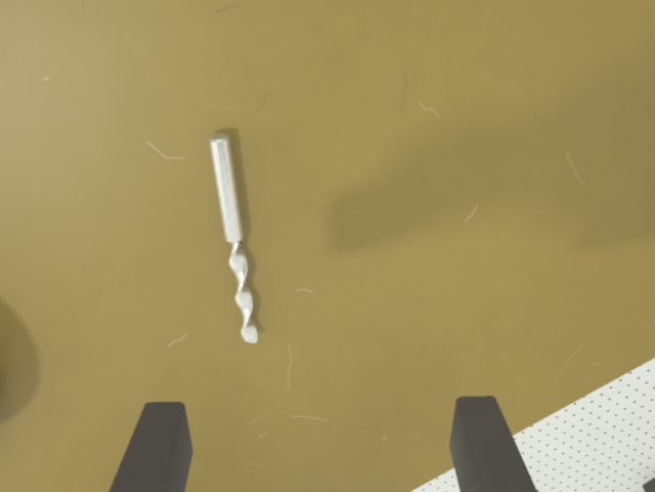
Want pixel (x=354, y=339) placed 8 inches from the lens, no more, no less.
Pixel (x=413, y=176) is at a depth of 7 inches.
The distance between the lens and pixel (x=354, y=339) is 9 inches.
